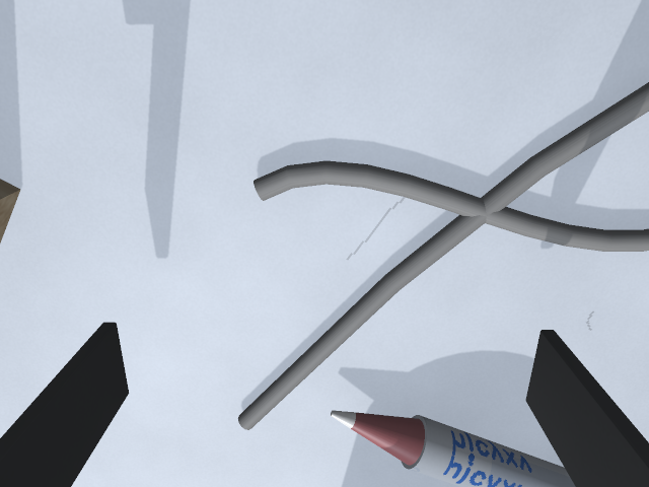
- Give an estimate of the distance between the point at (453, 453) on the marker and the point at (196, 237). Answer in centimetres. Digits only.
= 10.1
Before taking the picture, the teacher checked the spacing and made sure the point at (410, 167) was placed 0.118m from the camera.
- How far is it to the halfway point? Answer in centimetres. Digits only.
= 5.9
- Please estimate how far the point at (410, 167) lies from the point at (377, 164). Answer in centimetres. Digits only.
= 0.9
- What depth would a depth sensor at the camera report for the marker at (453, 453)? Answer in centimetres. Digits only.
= 14
